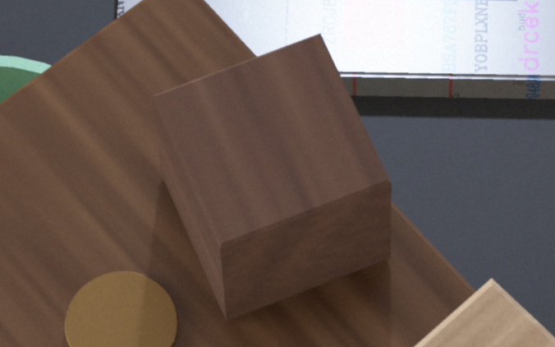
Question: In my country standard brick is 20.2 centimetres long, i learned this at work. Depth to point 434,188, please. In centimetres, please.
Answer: 101.3

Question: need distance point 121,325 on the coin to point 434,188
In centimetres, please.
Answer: 35.3

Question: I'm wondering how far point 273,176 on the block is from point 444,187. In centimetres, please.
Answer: 36.9

